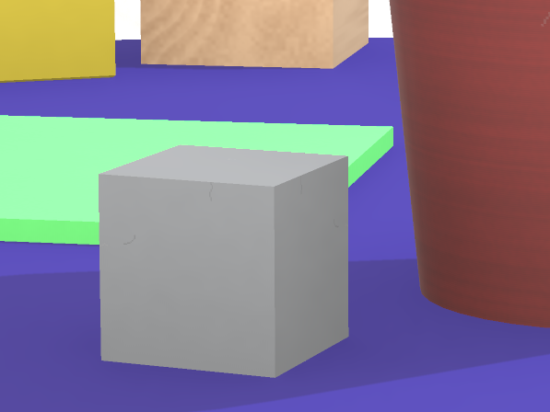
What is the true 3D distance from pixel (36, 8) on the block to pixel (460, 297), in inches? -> ~9.7 in.
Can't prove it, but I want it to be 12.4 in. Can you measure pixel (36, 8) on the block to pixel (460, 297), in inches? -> ~9.7 in.
